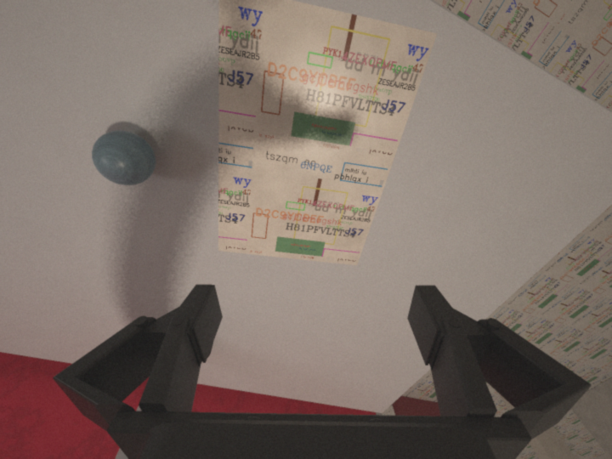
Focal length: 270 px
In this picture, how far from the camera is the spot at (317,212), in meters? The camera is 0.367 m from the spot at (317,212).
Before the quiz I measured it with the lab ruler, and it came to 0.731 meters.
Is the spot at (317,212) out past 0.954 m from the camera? no
